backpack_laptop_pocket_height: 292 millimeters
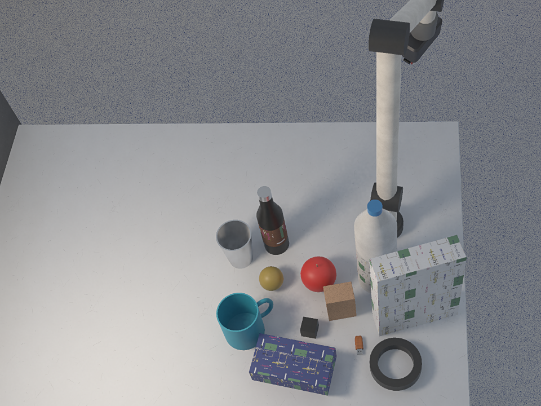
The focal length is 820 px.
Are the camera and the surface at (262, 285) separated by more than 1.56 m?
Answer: yes
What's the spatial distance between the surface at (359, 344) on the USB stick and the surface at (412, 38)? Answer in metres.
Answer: 0.7
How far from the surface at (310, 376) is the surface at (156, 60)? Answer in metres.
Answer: 2.09
